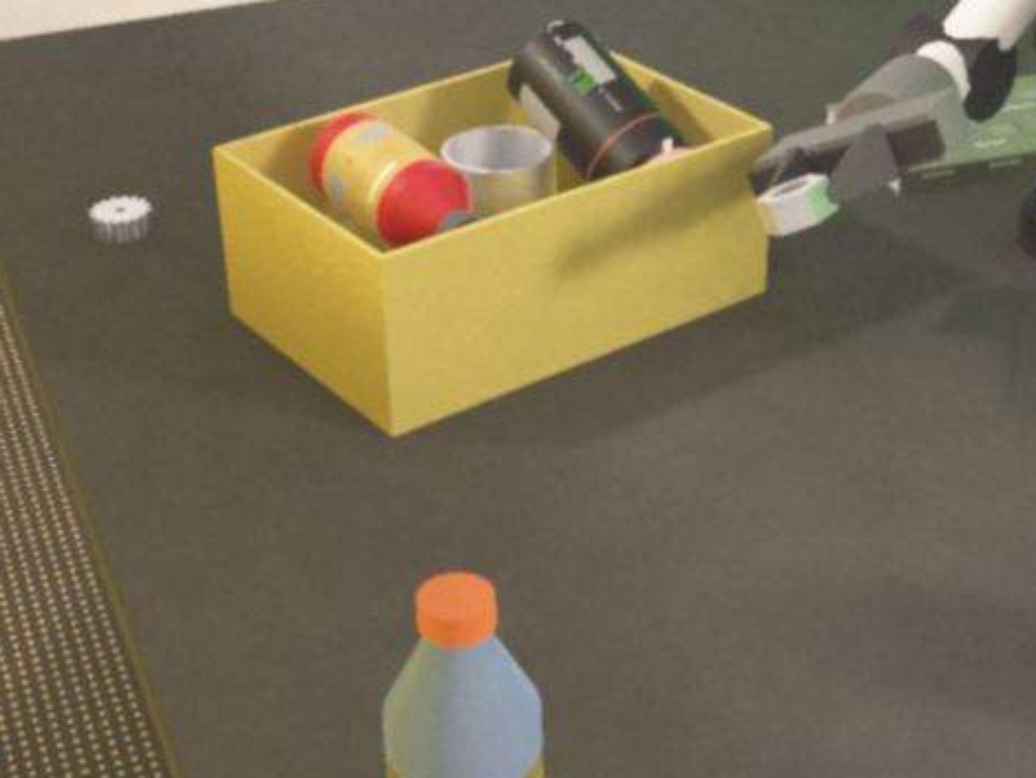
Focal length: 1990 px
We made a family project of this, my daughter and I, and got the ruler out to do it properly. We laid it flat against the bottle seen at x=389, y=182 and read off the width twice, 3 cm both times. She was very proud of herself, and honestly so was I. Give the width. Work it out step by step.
Physical size ≈ 3.0 cm (as stated)
There's nothing to calculate: the width is 3.0 cm.
